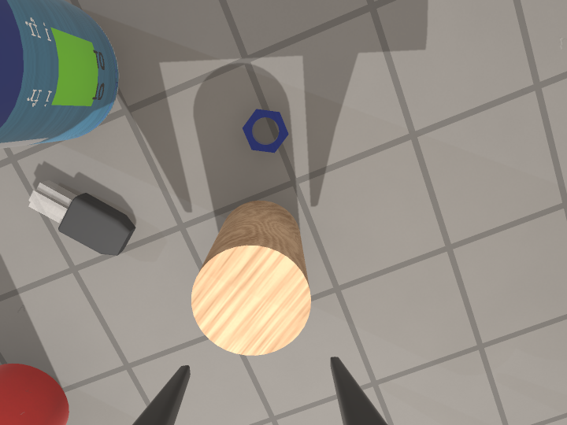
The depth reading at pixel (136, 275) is 186 millimeters.
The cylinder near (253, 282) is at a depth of 121 millimeters.
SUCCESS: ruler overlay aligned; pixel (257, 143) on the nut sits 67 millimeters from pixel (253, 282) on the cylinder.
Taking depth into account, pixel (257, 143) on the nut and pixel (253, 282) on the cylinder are 67 millimeters apart.
